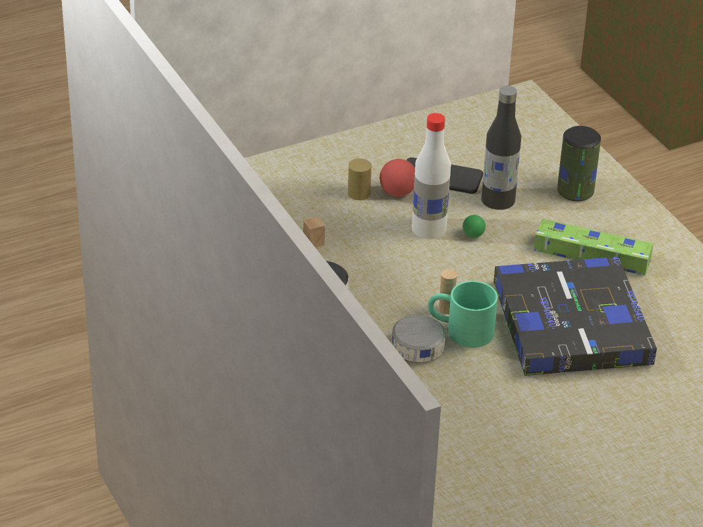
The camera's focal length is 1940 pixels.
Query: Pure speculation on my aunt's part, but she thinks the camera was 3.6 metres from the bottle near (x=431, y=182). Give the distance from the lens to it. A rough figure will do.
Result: 3.3 metres.
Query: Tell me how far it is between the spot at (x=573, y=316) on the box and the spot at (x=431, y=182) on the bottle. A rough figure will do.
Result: 0.3 metres.
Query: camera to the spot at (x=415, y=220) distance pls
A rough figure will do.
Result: 3.3 metres.
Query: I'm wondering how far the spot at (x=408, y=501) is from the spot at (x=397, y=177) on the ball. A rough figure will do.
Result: 1.1 metres.
